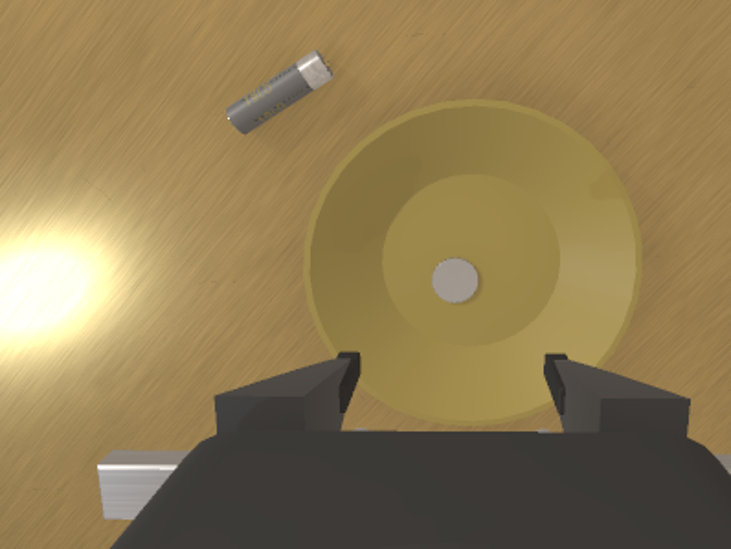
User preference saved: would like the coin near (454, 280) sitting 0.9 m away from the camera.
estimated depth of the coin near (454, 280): 0.27 m
